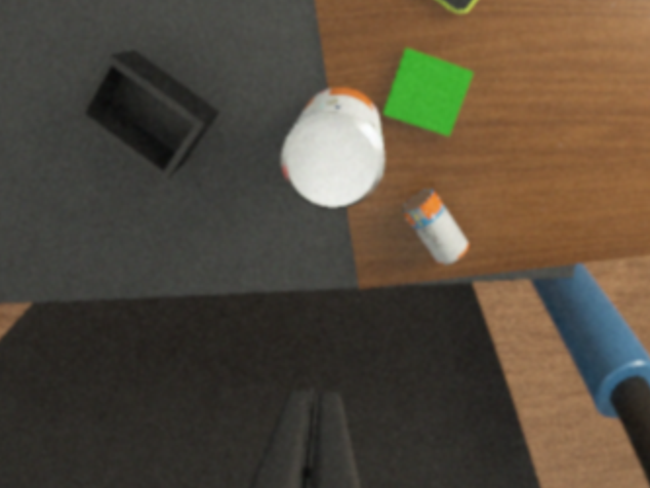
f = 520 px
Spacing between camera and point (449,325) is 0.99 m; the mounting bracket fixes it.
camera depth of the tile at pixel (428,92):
0.416 m
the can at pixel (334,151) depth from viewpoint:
0.327 m
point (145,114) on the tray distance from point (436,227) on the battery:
0.278 m
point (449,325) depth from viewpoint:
0.99 m
